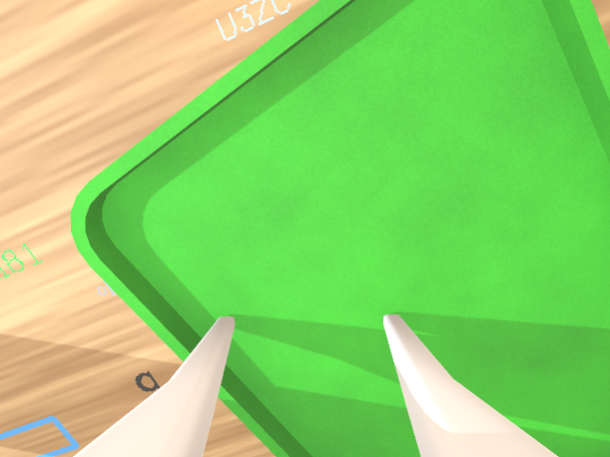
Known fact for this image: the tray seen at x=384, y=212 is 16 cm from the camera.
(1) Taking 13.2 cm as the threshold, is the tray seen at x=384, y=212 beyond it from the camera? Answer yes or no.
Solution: yes
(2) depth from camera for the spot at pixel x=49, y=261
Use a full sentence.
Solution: The distance between the lens and the spot at pixel x=49, y=261 is 17.1 cm.
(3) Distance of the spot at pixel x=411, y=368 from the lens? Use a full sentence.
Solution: The camera sees the spot at pixel x=411, y=368 at a depth of 13.6 cm.
